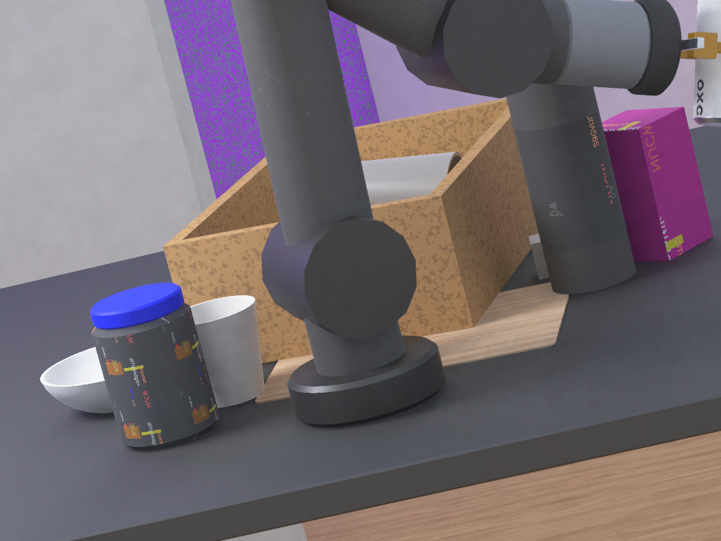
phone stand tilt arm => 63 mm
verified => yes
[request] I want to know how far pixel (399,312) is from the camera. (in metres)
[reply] It's 2.39 m away.
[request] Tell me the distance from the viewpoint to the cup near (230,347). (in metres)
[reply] I'd estimate 2.52 m.
